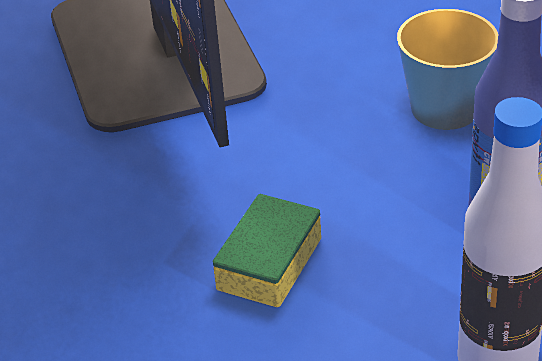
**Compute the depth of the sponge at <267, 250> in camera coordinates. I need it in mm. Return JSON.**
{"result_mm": 990}

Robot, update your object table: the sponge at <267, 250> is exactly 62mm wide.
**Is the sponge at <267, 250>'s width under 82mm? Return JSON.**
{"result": true}

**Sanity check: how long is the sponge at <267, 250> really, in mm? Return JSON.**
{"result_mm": 89}

